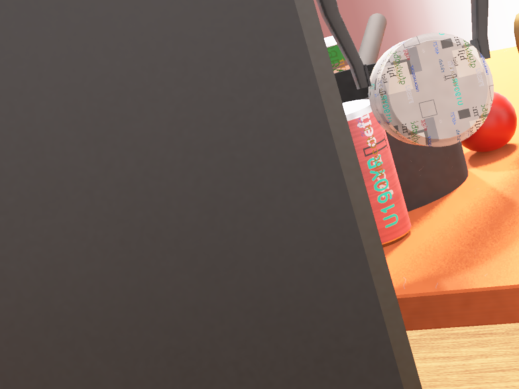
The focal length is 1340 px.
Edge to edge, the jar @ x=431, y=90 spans 9.9cm.
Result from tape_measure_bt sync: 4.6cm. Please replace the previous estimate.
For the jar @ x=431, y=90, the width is 4.6cm.
